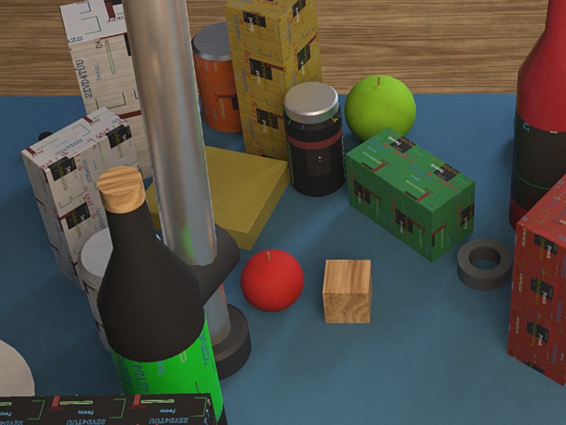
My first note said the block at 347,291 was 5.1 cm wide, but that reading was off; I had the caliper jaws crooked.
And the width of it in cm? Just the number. 4.5
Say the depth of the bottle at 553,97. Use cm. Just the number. 100.3
